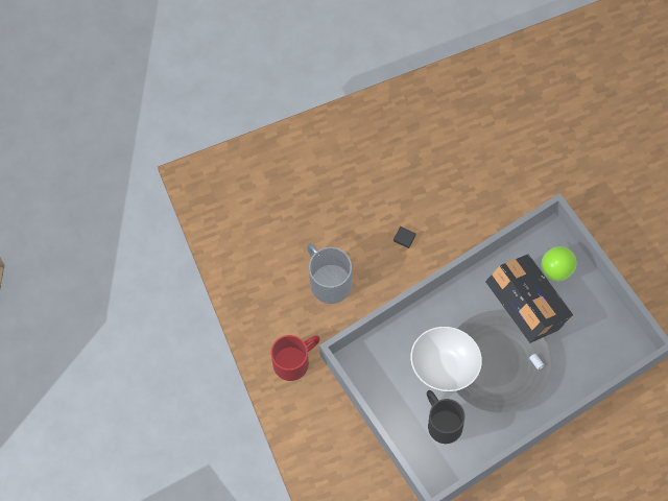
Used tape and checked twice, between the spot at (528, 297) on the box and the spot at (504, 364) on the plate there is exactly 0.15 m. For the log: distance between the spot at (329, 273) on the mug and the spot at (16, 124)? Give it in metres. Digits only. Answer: 1.17
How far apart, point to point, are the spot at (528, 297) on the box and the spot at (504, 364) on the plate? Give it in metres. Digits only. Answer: 0.15
